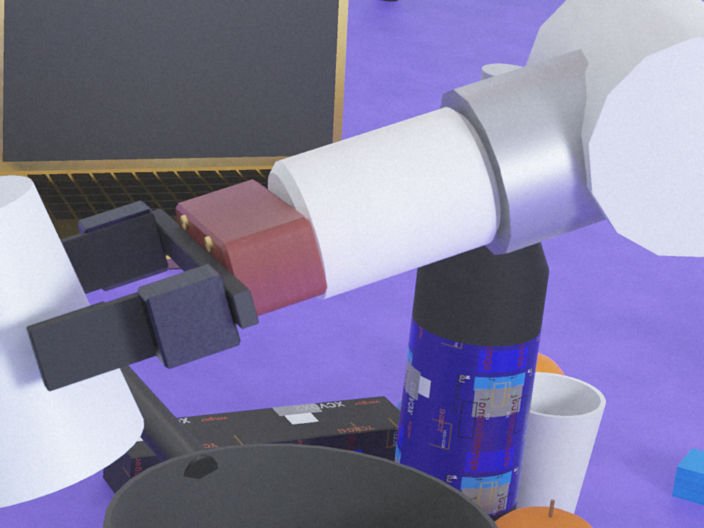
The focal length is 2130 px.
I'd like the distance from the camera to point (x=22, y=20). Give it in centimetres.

180.3

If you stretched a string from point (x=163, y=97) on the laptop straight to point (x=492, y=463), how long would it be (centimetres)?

72

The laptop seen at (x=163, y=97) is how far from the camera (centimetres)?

186.3

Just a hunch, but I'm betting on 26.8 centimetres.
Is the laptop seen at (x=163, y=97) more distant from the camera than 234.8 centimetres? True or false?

false

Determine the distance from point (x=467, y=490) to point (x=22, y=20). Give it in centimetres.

74.2

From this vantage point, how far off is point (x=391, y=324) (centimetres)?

162.2

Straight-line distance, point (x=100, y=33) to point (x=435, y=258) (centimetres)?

117.2

